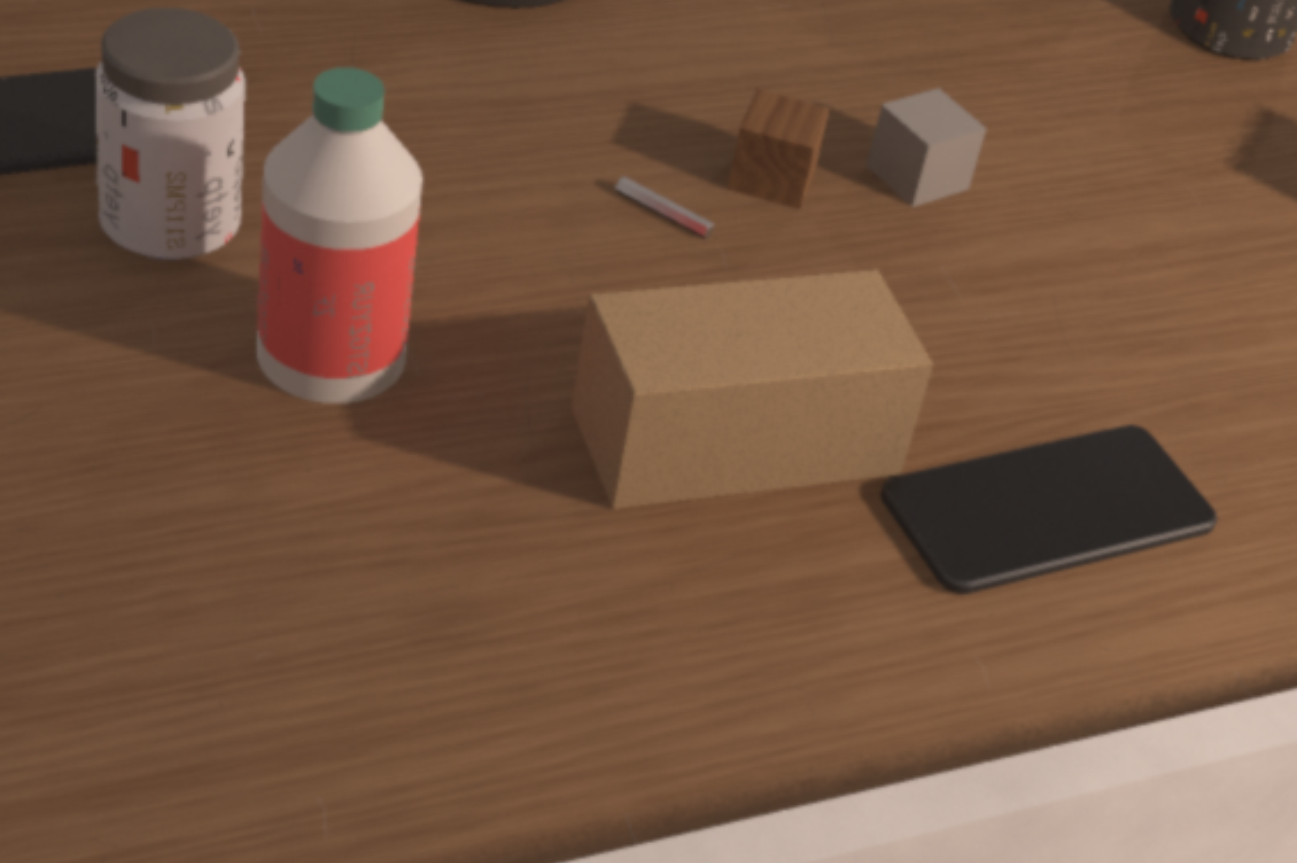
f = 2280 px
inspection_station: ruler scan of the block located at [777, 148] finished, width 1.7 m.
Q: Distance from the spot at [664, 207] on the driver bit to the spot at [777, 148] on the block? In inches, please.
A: They're about 2.7 inches apart.
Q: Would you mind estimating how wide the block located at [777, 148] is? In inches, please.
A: I think there's been a mix-up: it looks like 1.7 inches, not 1.7 m.
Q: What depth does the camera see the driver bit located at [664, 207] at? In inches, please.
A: It's roughly 47.1 inches from the lens.
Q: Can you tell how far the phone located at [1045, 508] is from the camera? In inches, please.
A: The phone located at [1045, 508] sits about 42 inches away.
